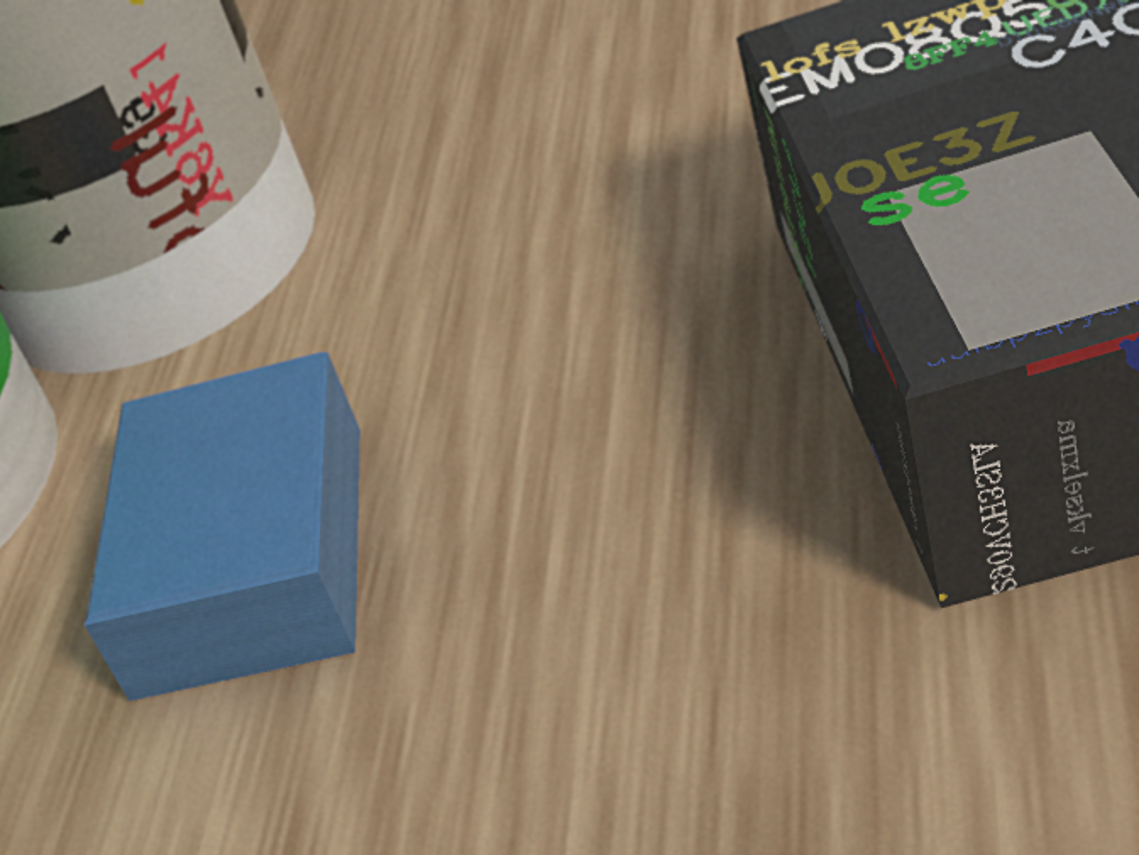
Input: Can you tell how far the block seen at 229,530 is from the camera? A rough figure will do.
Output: 9 inches
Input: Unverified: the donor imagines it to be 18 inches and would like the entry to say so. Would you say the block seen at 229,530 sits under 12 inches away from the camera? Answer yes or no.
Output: Yes
